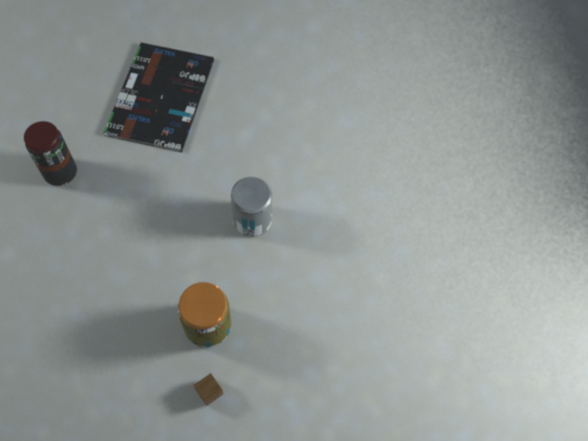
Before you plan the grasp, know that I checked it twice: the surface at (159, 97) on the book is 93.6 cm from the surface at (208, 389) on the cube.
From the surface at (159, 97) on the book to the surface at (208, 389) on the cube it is 93.6 cm.
